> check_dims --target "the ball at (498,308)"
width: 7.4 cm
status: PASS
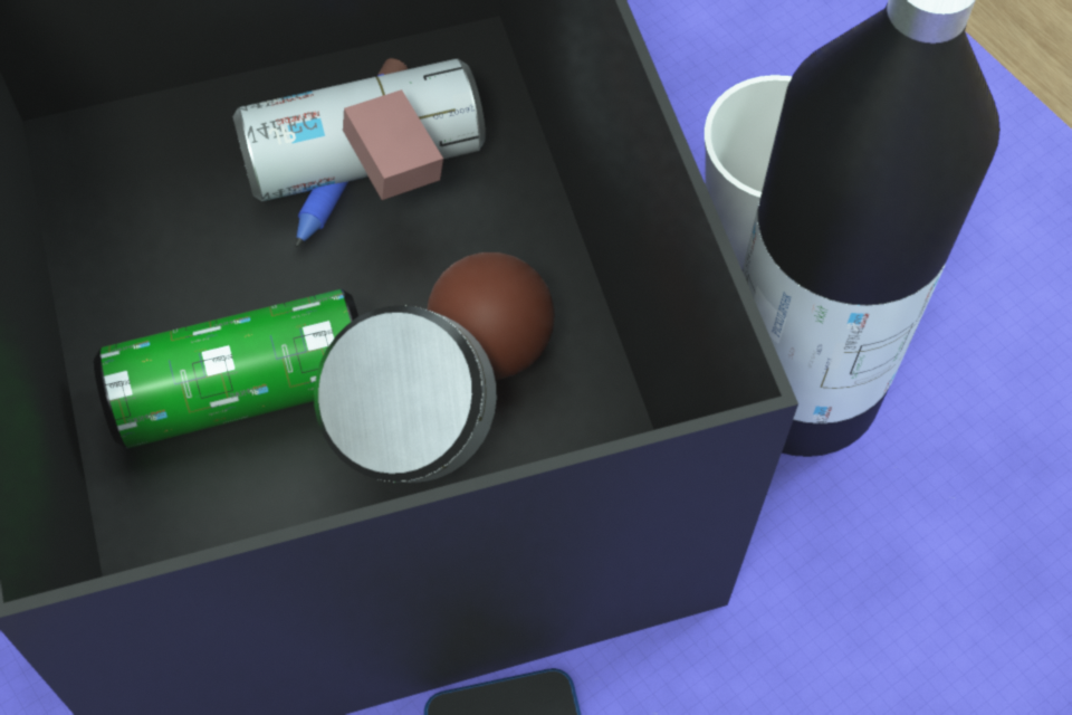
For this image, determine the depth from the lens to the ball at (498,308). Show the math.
True size ≈ 7.4 cm (your figure)
Opposite edges: (455, 263), (542, 352)
Size in the image = √((542 - 455)² + (352 - 263)²) = 124 px
Focal length ≈ 1560 px
Depth = focal length × true size / size in the image = 1560 × 7.4 / 124 = 93.1 cm
